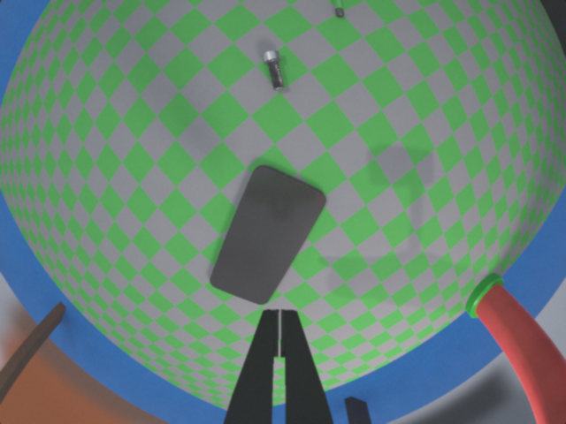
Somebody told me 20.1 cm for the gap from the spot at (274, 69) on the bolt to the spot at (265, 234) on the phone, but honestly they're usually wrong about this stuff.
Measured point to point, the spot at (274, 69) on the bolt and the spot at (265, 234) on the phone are 14.7 cm apart.
